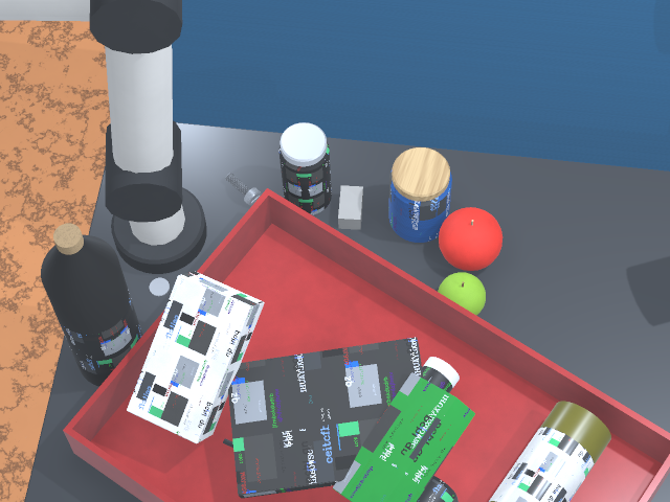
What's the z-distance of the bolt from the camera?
2 metres
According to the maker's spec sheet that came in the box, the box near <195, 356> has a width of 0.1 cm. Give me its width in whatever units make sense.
That 0.1 cm doesn't fit this picture. I'd estimate 0.1 metres.
